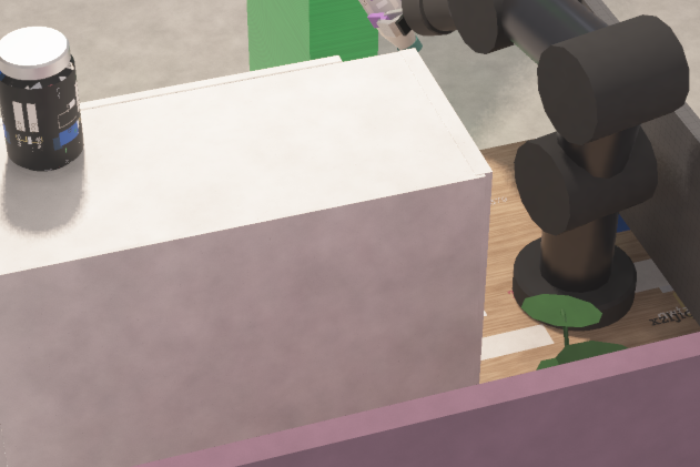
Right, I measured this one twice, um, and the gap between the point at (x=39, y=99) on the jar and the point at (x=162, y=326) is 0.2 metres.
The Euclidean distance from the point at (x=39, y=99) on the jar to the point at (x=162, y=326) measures 0.2 metres.
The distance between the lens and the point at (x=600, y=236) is 1.9 metres.
